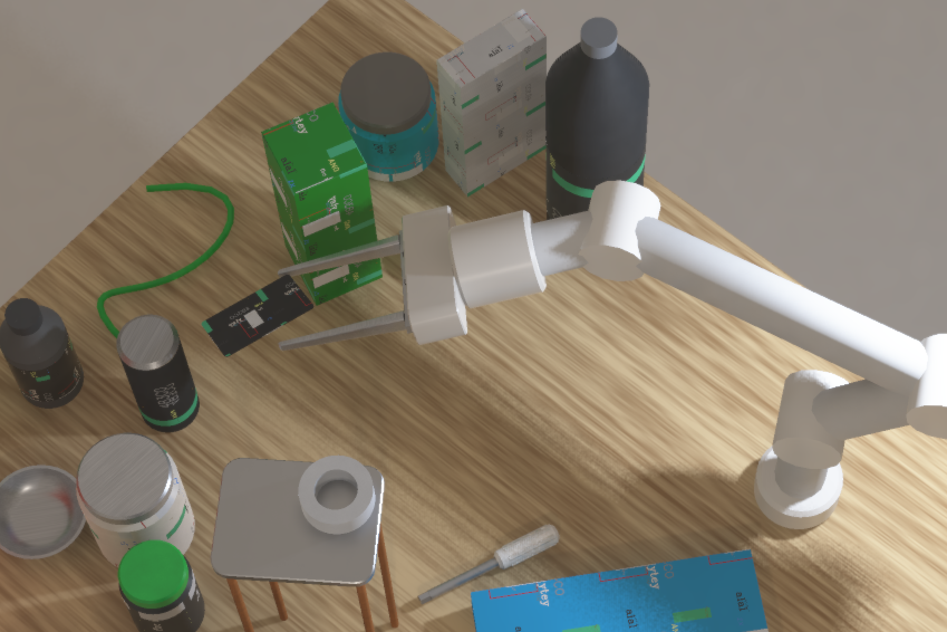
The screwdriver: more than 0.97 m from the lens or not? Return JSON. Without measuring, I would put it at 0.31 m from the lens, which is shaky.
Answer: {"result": true}
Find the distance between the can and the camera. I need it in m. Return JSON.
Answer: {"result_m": 1.97}
